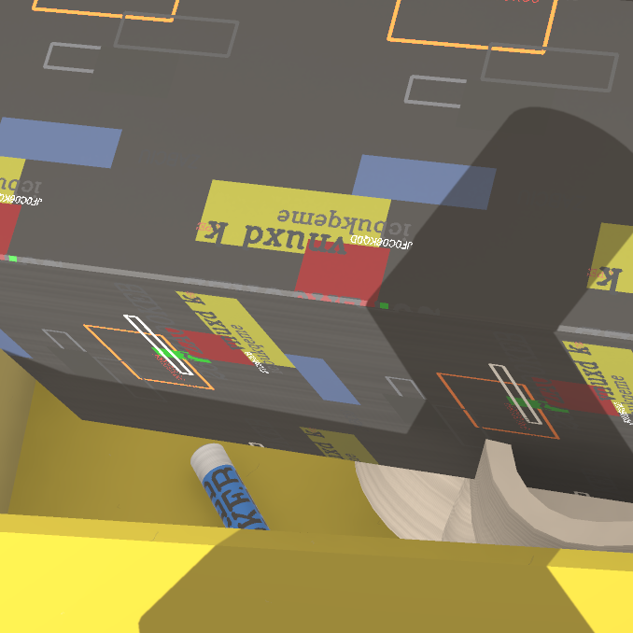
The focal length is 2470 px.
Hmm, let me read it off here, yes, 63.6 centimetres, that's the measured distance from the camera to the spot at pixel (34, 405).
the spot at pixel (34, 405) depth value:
63.6 centimetres
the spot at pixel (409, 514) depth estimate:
56.8 centimetres
